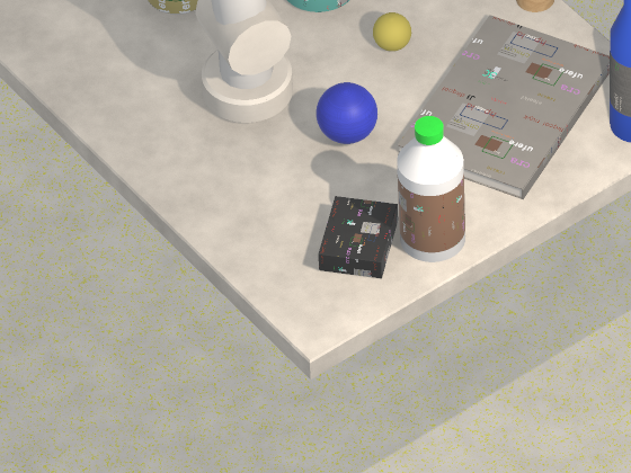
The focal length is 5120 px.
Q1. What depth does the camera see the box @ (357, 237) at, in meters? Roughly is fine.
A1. 5.4

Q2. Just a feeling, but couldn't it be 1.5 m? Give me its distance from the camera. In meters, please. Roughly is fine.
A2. 5.4

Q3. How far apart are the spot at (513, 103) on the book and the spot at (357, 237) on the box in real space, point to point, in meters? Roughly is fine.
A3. 0.3

